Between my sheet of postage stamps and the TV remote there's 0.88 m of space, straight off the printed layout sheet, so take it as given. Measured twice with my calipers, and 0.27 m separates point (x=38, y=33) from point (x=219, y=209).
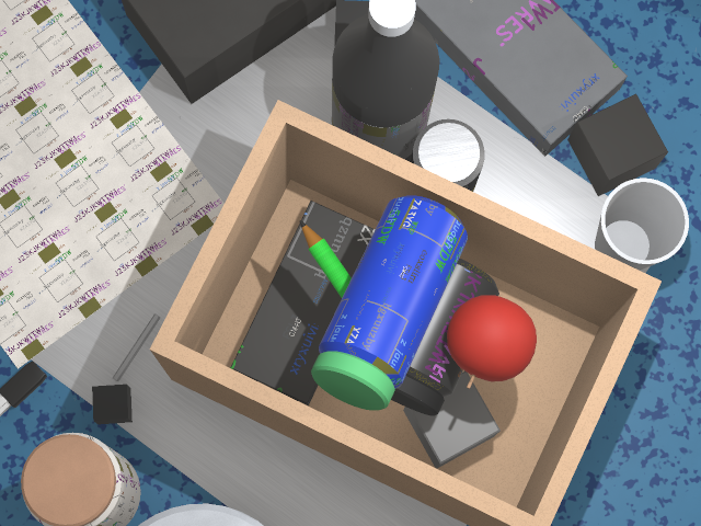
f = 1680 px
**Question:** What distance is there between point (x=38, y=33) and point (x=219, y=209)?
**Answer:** I get 0.27 m.

